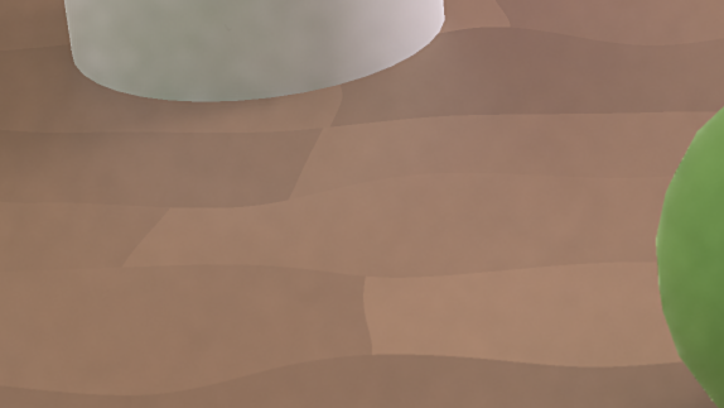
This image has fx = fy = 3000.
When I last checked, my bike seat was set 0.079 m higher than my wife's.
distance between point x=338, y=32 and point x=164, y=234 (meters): 0.072
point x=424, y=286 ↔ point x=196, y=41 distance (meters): 0.102
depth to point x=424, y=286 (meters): 0.494
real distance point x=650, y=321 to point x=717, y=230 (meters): 0.072
